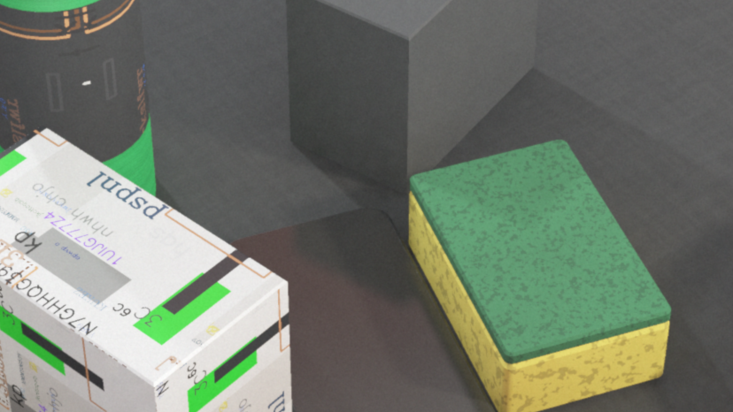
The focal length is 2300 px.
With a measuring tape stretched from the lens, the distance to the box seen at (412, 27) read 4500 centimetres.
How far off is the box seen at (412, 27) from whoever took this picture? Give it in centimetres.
About 85.6 centimetres, going by the photo. Is 4500 centimetres a typo?

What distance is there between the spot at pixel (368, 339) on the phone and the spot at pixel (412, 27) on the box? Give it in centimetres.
11.8 centimetres or so.

